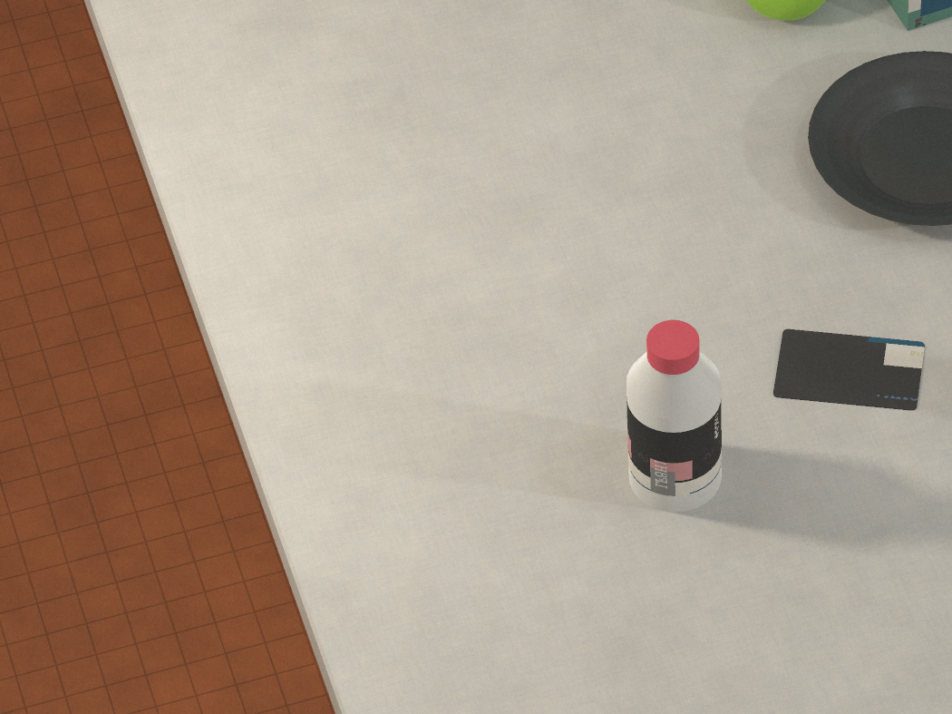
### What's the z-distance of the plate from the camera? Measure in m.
2.77 m

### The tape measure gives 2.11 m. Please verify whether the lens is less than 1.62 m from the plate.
No

